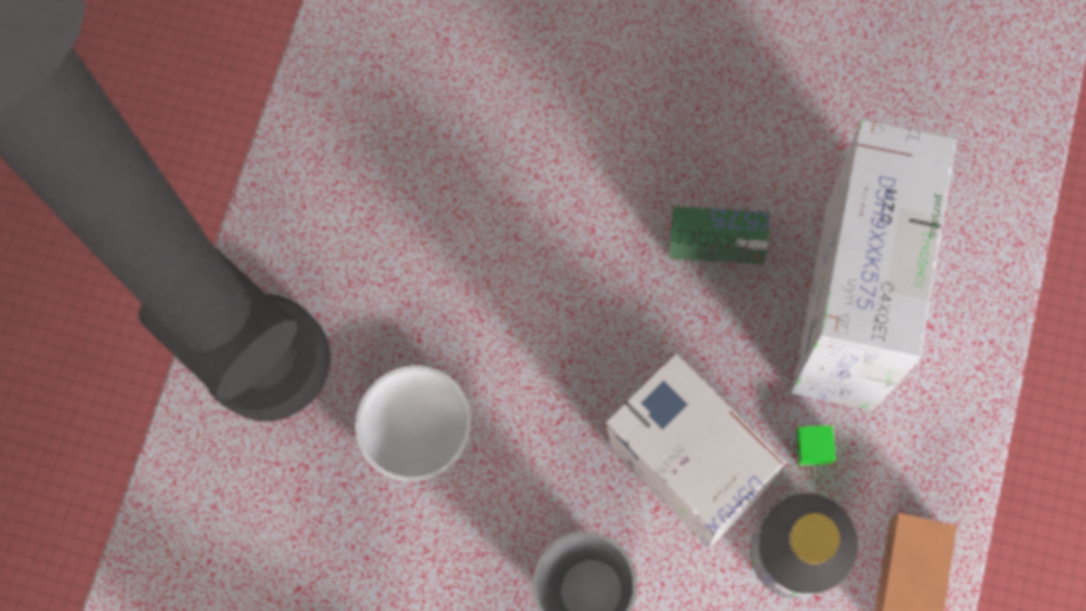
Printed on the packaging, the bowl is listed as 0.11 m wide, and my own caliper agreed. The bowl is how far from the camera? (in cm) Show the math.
Actual span ≈ 11.0 cm (given)
Edge pixels: (356, 424), (469, 424)
Span in pixels = 469 - 356 = 113 px
Focal length ≈ 1520 px
Depth = focal length · actual span / span in pixels = 1520 · 11.0 / 113 = 148.0 cm
